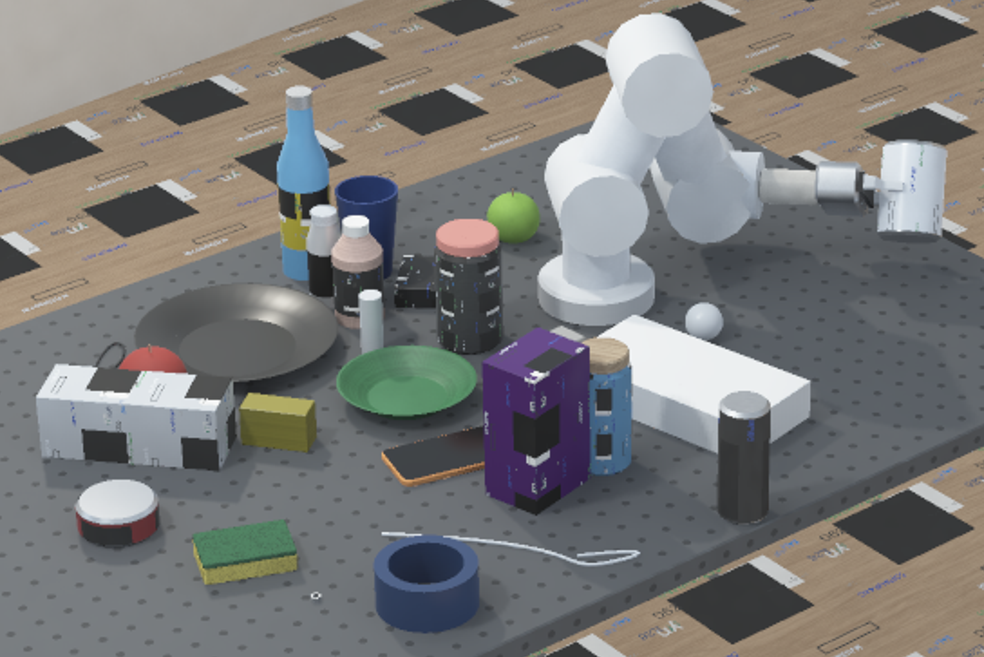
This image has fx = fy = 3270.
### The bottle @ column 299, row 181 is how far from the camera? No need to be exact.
380 centimetres

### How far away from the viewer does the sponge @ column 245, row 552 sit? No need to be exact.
330 centimetres

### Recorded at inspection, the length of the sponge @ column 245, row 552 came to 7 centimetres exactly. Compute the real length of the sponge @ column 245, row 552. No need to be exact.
7 centimetres

